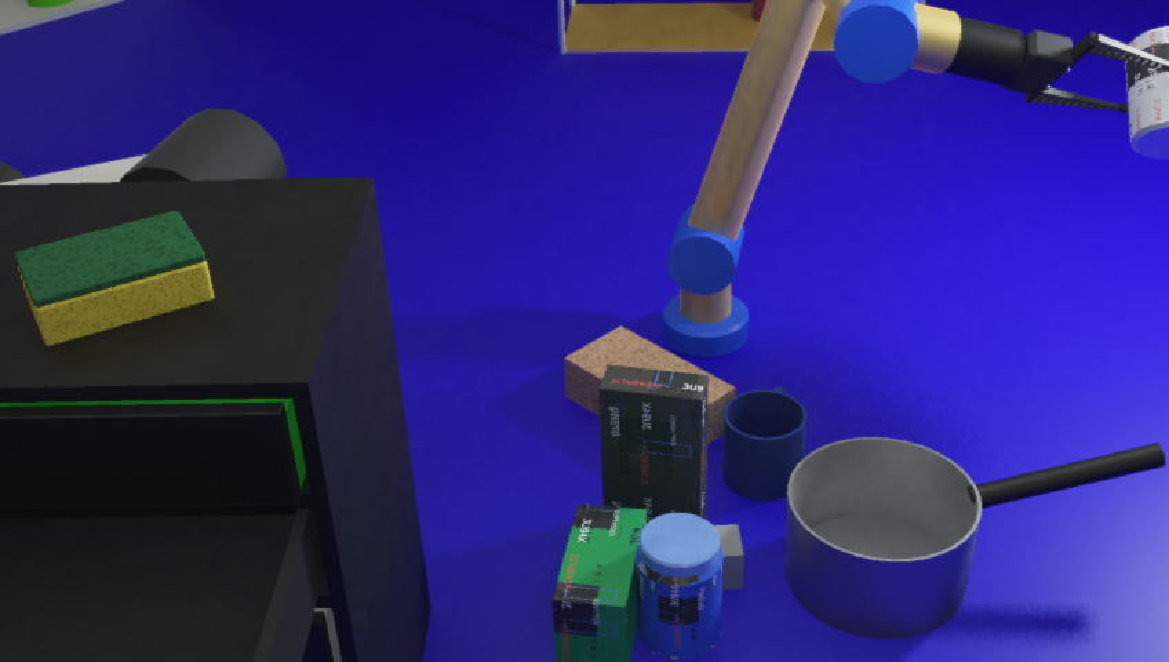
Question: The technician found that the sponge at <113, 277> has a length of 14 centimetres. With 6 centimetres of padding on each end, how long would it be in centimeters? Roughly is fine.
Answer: 26 centimetres.

